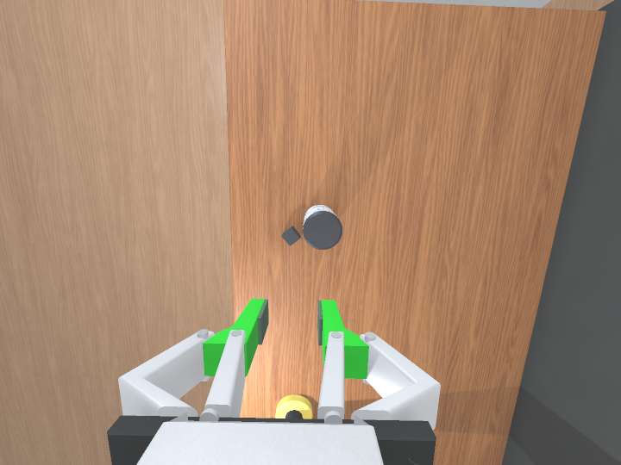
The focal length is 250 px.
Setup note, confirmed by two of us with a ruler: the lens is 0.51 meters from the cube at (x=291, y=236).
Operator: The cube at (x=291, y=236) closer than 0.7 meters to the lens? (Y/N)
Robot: Y
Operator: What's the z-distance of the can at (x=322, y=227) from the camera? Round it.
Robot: 0.41 meters
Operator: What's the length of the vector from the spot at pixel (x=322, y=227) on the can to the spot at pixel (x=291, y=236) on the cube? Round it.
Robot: 0.12 meters
